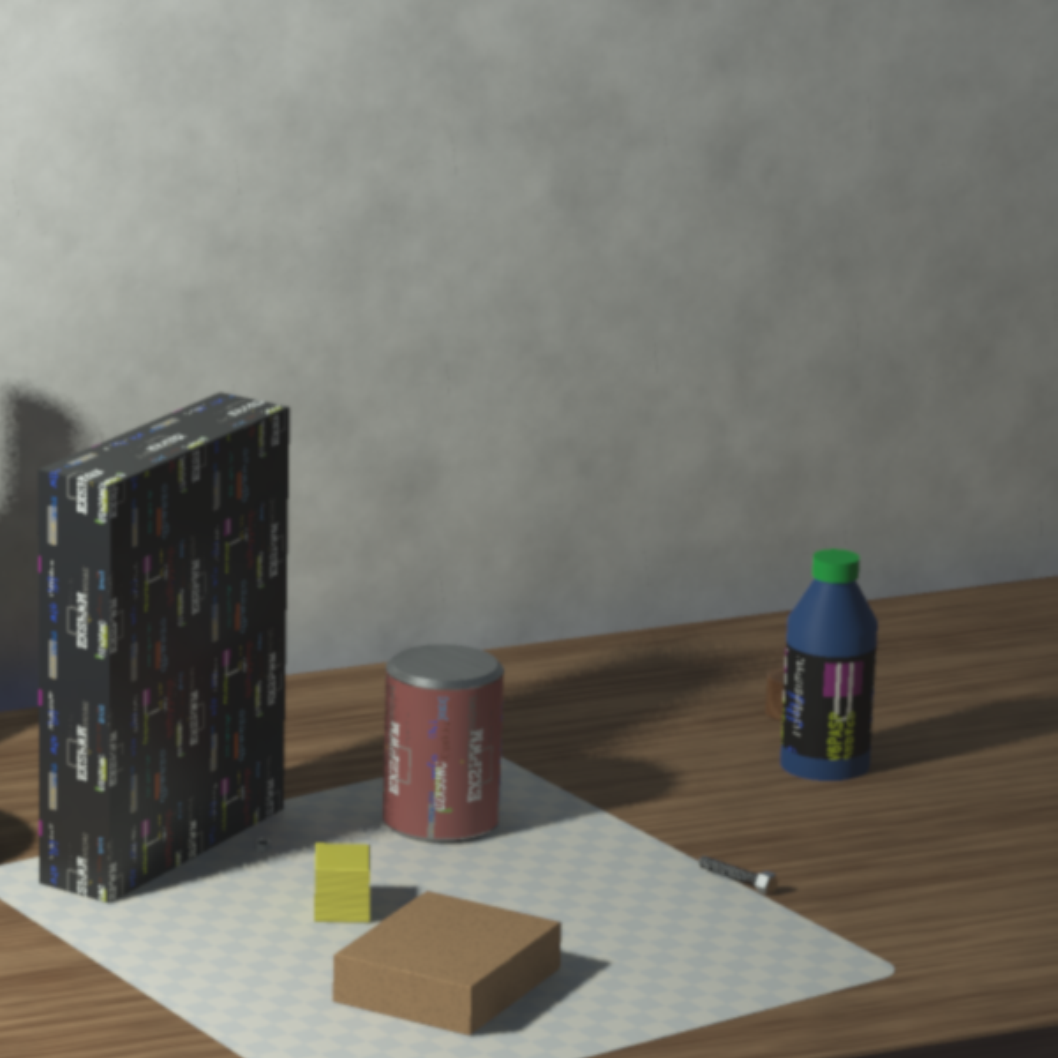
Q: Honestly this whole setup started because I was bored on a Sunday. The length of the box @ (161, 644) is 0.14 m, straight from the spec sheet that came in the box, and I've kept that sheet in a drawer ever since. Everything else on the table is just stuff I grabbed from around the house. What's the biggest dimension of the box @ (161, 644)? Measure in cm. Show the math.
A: Real size ≈ 14.0 cm (given)
No estimate is needed, so the answer is 14.0 cm.
